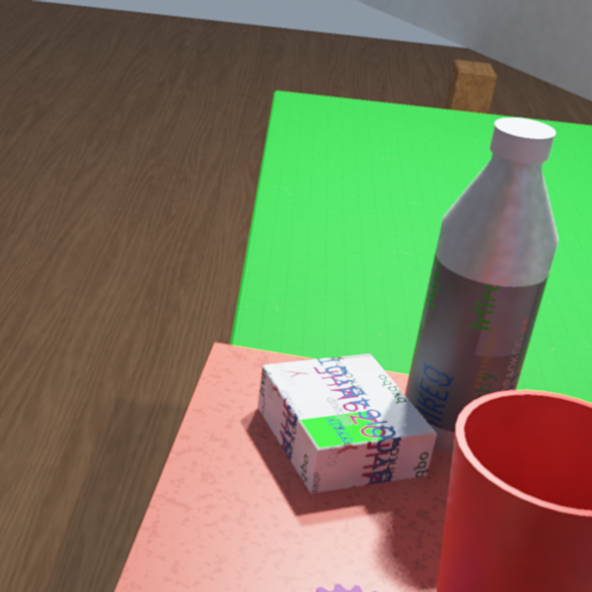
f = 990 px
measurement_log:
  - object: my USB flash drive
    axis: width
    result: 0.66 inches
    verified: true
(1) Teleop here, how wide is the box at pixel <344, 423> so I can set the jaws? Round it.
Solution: 3 inches
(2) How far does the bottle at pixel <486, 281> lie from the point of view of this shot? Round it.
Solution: 20 inches
